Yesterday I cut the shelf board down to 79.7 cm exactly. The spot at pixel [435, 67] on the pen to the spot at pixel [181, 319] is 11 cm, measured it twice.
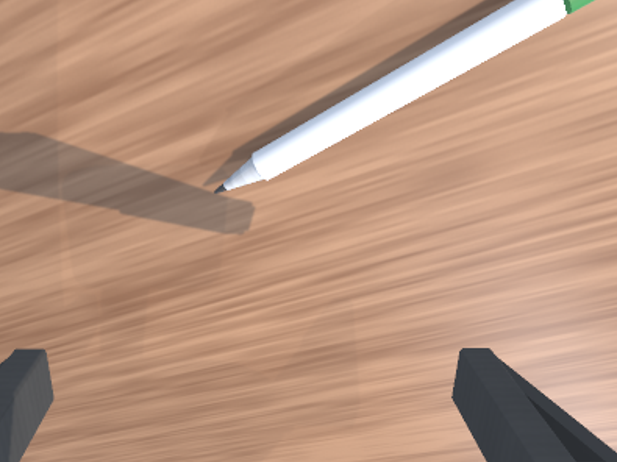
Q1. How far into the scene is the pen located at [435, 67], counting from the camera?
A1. About 9.9 cm

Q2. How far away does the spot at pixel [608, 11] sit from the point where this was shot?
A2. About 10 cm

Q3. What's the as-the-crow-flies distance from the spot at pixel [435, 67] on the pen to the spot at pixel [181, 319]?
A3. 11 cm

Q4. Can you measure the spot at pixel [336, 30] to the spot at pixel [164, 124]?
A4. About 4.6 cm

